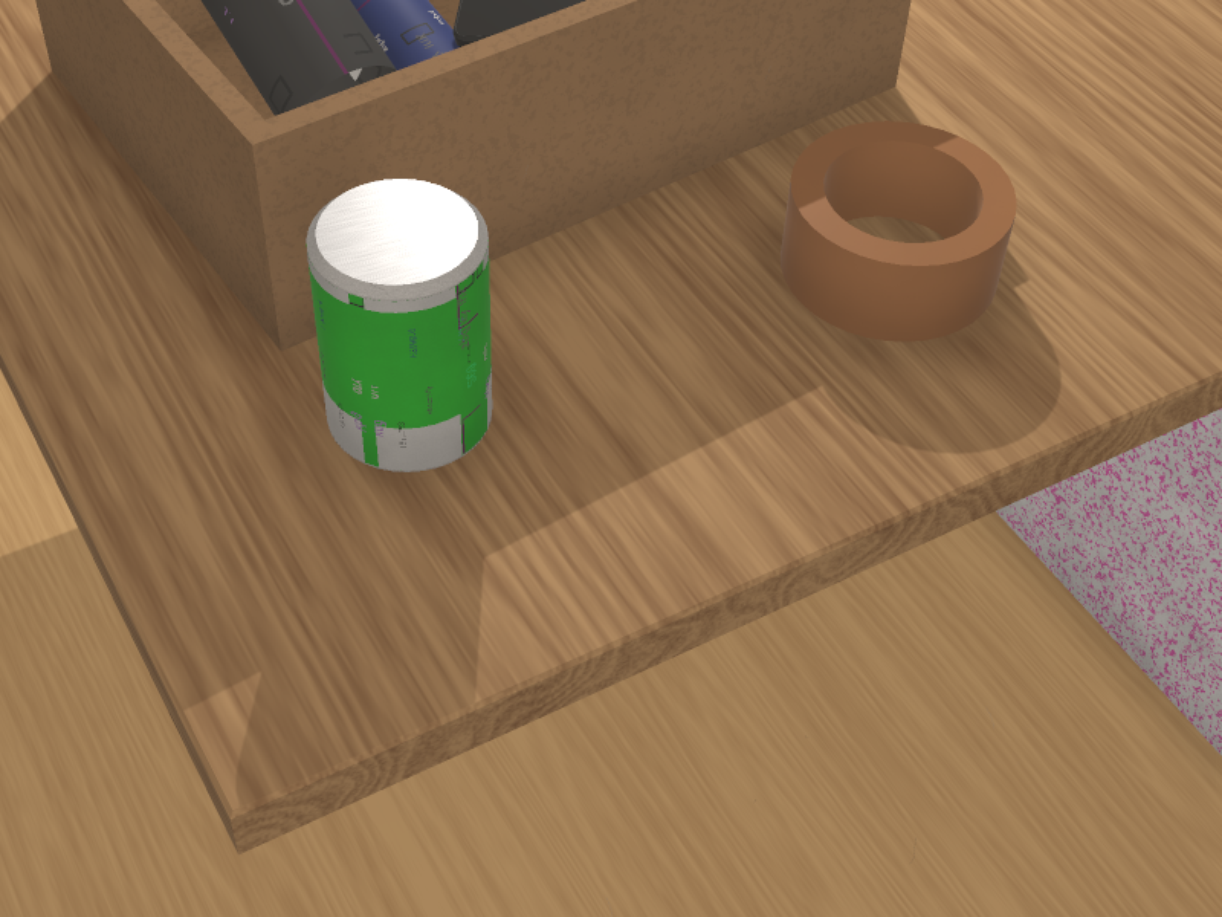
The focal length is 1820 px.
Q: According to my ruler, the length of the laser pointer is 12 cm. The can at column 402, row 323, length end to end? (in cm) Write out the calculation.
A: Distance ~ 77.3 cm
Endpoints: (395, 179), (405, 471)
Size in pixels = sqrt((405 - 395)**2 + (471 - 179)**2) = 292 px
Actual size = distance * size in pixels / focal length = 77.3 * 292 / 1820 = 12.4 cm
